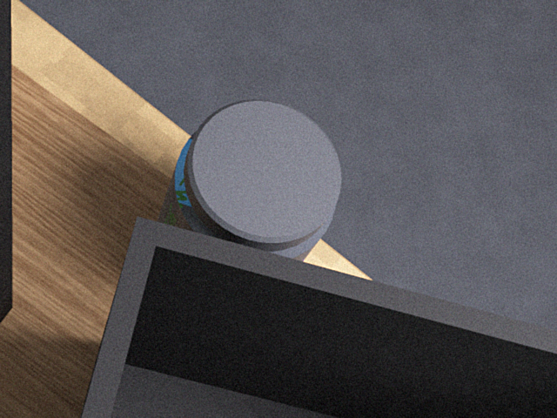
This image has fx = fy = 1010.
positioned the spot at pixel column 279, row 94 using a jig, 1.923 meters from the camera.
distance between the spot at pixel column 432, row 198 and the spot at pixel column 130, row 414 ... 1.319 meters
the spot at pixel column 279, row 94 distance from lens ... 1.923 meters
